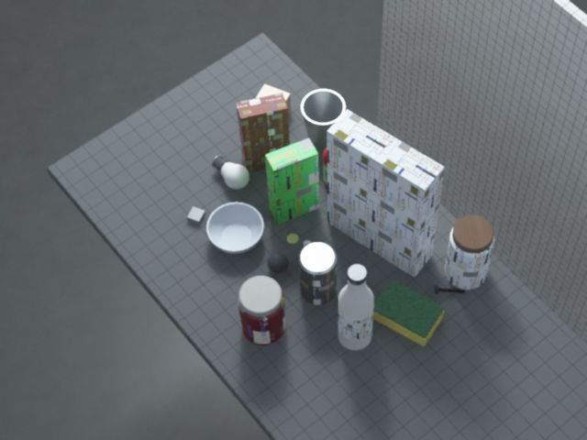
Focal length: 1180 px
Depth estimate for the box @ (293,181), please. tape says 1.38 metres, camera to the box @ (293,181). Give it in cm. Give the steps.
Distance from the camera = 138.0 cm (your figure)
No estimate is needed, so the answer is 138.0 cm.
